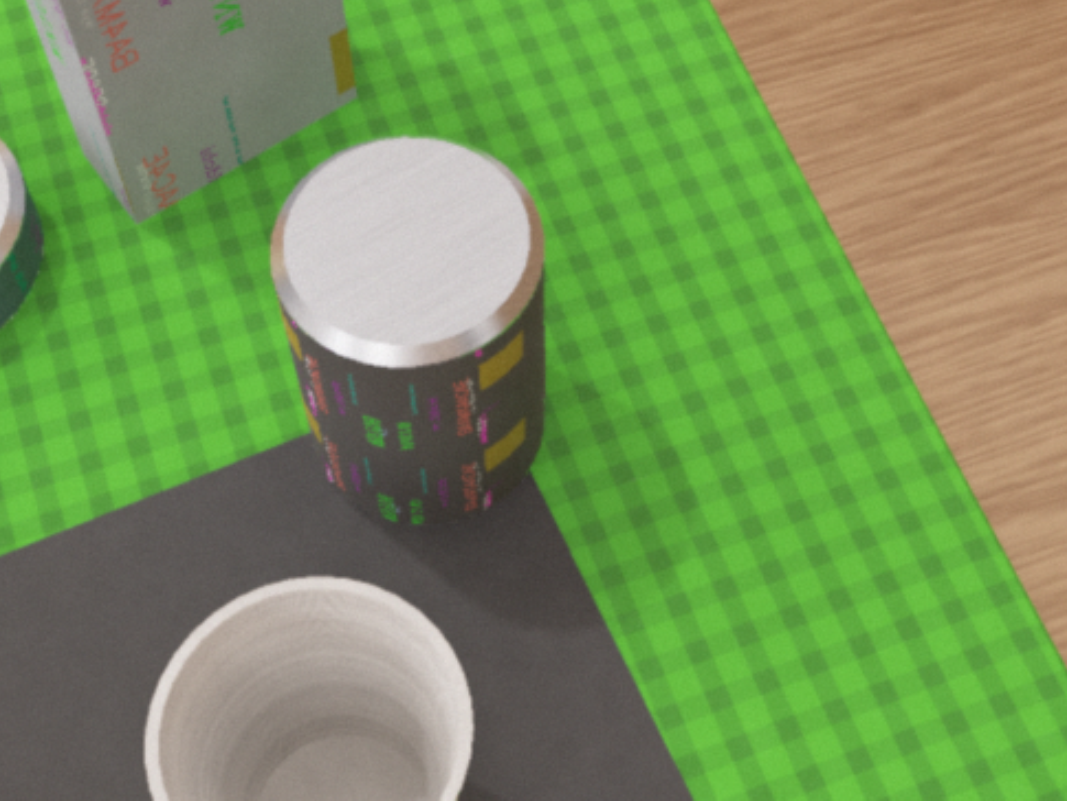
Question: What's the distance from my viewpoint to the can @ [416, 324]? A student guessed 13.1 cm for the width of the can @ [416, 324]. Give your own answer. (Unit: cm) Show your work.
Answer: True size: about 7.1 cm
Edge pixels: (287, 330), (544, 330)
Apparent size = 544 - 287 = 257 px
Focal length: about 1840 px
Depth = focal length * true size / apparent size = 1840 * 7.1 / 257 = 50.8 cm
